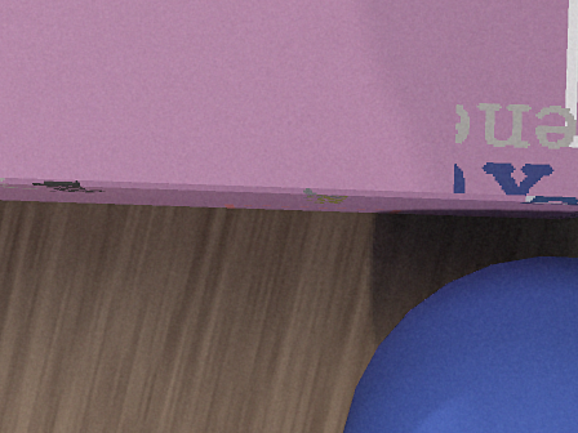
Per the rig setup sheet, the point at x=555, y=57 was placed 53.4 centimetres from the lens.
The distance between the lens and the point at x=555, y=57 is 53.4 centimetres.
